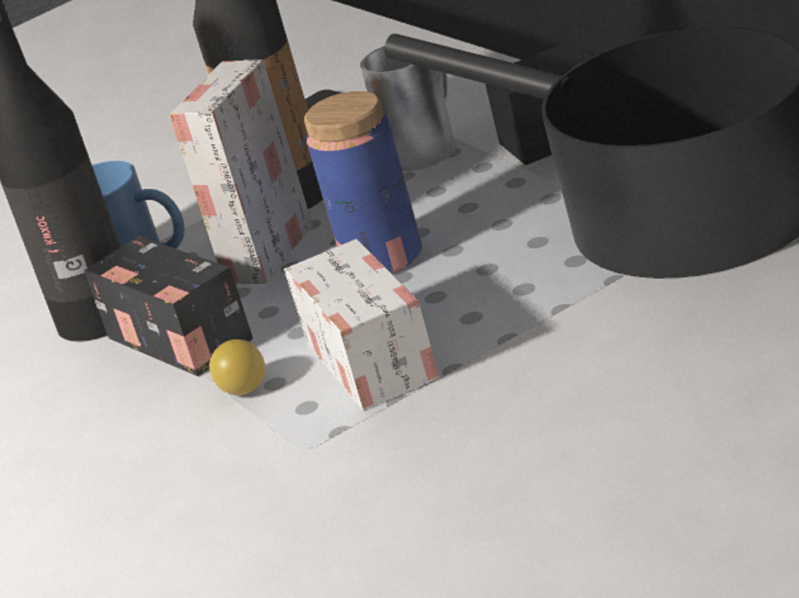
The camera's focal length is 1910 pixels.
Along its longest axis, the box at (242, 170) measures 0.18 metres.
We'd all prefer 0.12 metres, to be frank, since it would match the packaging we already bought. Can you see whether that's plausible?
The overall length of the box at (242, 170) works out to 0.18 metres.
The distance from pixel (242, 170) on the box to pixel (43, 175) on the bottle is 0.17 metres.
